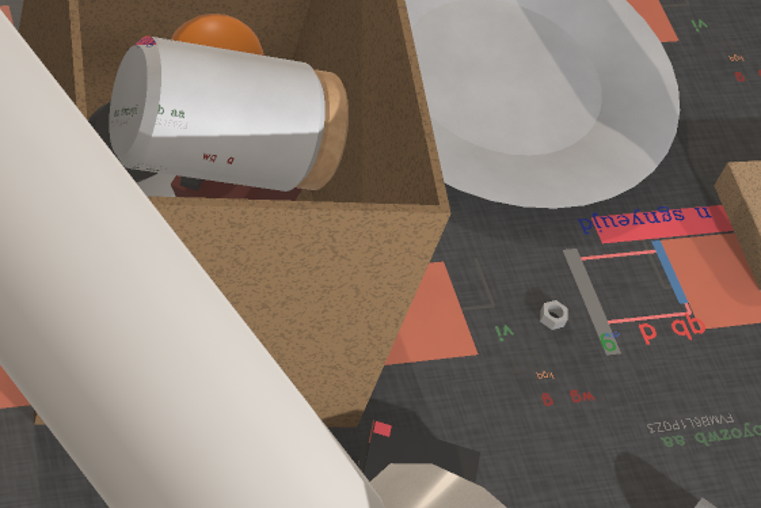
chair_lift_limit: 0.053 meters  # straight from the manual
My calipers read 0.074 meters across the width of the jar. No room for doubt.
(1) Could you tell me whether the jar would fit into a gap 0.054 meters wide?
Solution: No.
